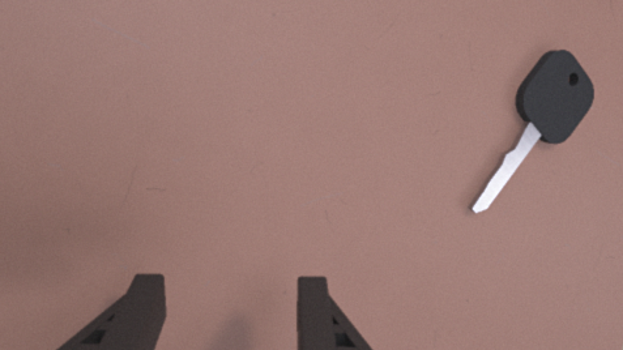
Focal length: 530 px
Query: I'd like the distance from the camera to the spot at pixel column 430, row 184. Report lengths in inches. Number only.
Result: 5.8
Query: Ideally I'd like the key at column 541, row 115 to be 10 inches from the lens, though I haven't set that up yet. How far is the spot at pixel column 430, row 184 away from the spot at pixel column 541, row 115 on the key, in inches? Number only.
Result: 1.6
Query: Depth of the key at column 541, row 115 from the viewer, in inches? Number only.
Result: 6.1
